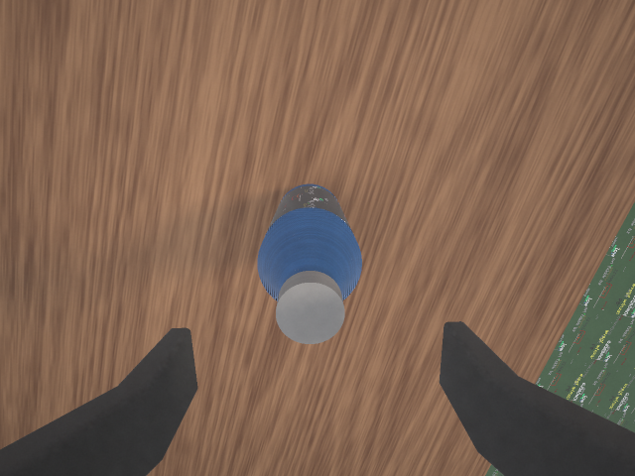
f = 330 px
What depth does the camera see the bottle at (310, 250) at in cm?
about 16.9 cm
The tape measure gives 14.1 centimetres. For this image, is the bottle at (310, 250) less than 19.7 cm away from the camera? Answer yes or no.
yes
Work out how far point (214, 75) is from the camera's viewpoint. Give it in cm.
about 24.2 cm
